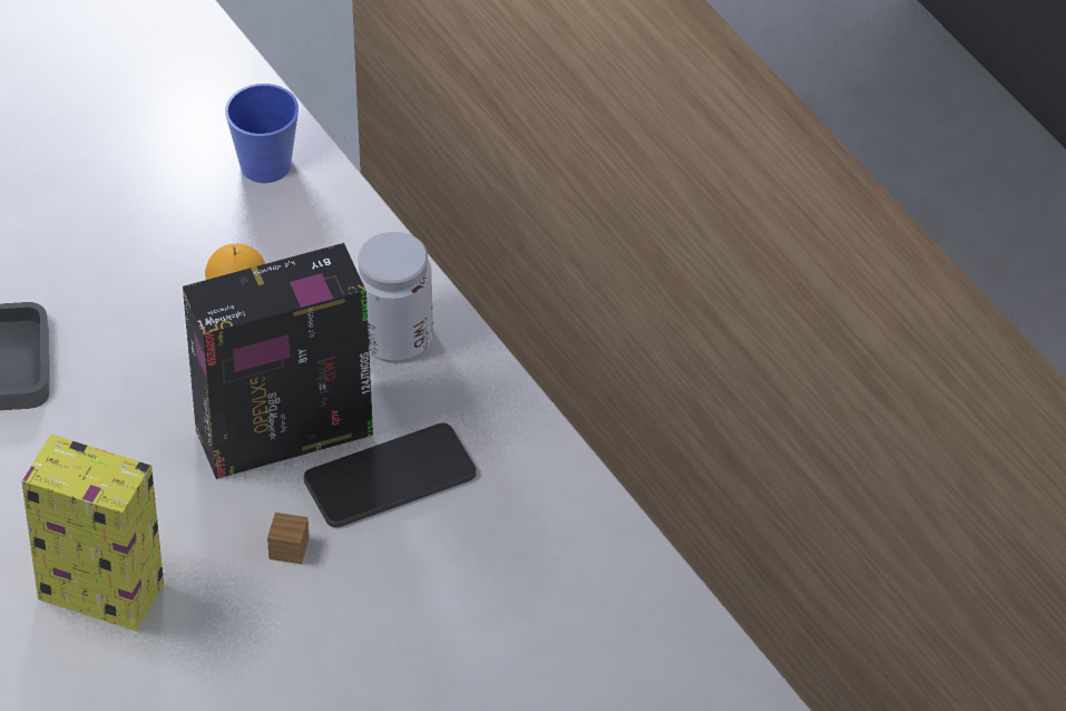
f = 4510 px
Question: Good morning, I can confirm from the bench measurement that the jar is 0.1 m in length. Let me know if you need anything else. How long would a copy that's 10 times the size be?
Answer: 1 m

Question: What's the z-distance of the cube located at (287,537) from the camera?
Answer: 3.27 m

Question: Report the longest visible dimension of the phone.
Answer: 0.12 m

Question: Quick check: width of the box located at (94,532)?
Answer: 0.09 m

